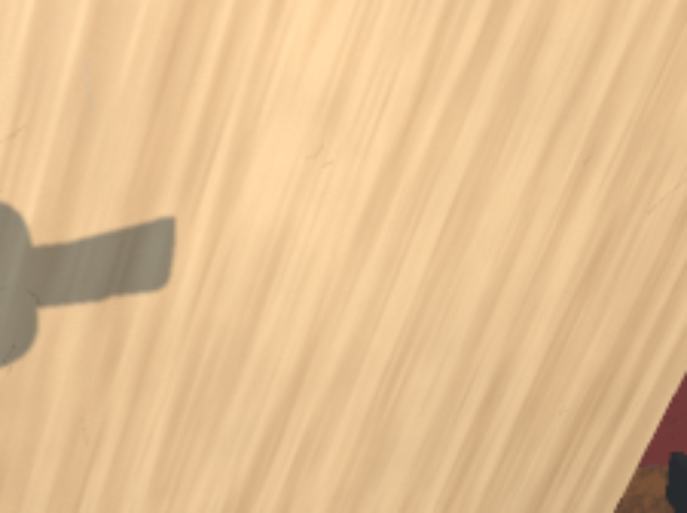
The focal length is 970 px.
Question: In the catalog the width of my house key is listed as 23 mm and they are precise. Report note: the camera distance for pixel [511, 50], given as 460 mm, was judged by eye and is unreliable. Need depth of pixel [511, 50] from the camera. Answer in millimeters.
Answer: 268 mm

